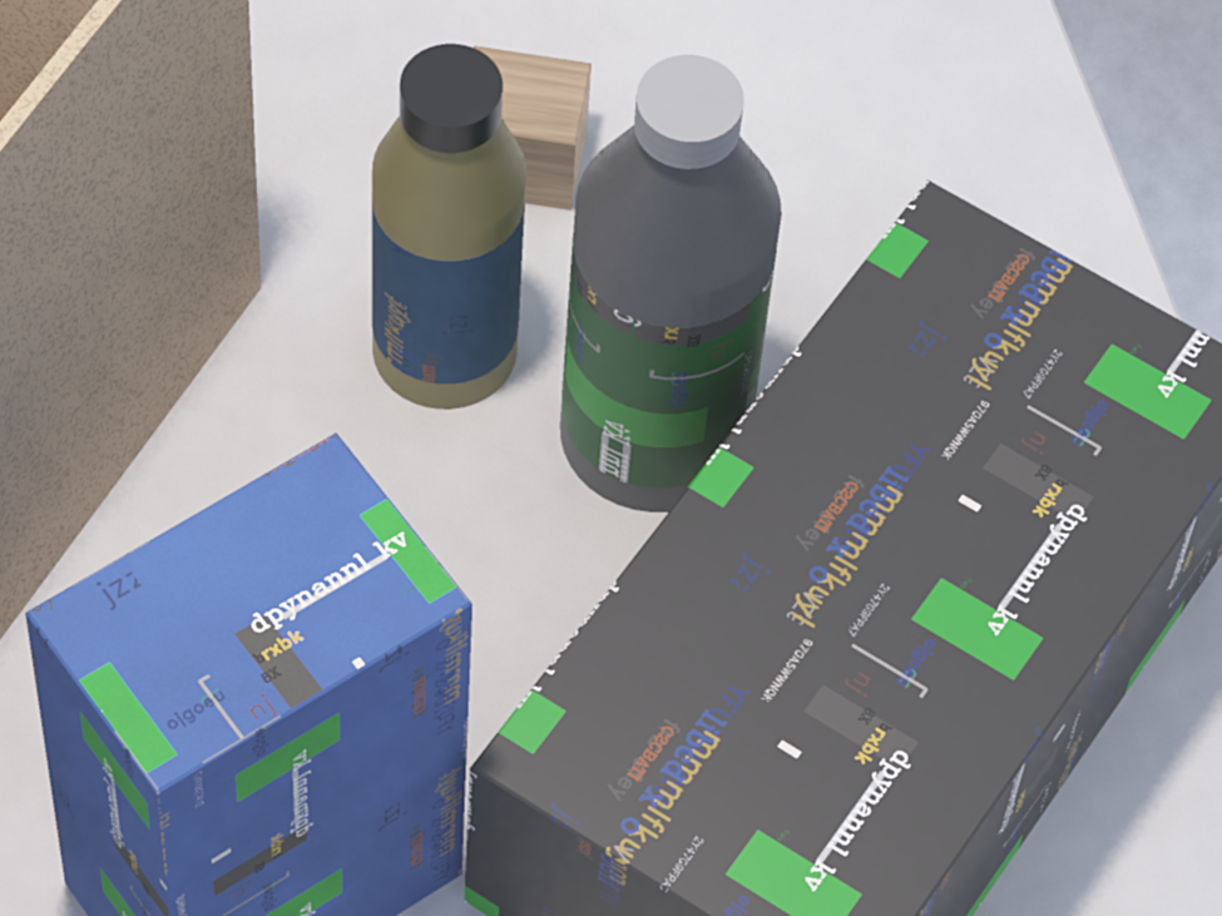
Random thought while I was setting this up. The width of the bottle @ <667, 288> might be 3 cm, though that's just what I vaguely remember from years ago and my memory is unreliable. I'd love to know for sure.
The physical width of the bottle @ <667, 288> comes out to 5.8 cm.
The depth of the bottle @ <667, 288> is 119 cm.
